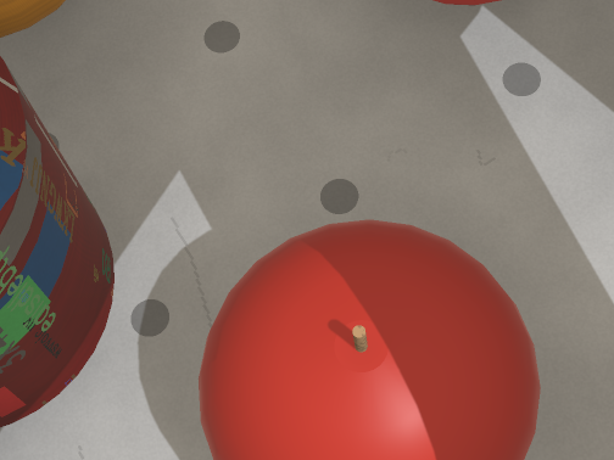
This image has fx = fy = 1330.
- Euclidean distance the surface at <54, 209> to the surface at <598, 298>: 138 mm
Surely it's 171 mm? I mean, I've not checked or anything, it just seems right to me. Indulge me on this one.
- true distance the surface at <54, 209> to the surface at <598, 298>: 138 mm
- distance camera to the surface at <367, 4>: 369 mm
